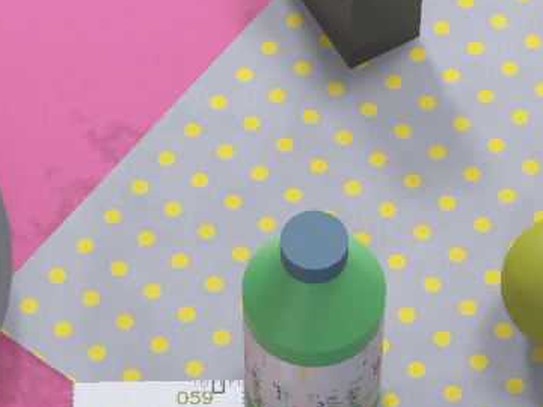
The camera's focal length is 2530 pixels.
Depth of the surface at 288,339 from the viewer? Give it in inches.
44.1 inches from the camera.
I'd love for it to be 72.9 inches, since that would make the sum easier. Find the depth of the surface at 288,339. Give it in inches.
The camera is 44.1 inches from the surface at 288,339.
